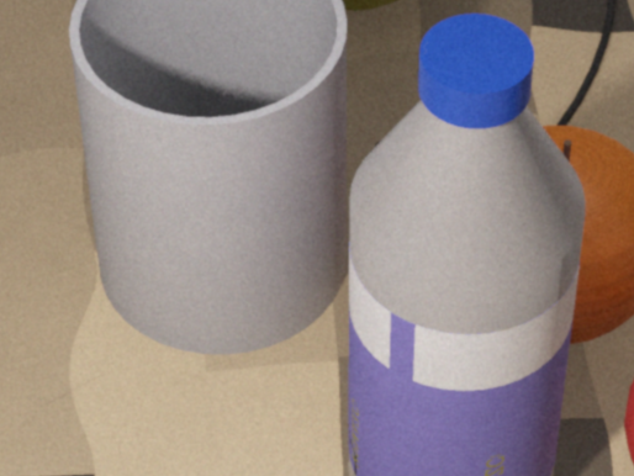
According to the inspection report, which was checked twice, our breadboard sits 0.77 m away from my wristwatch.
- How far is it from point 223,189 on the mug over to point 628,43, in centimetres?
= 22.6
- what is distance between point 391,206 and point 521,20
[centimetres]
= 27.6
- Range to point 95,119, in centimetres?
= 71.2
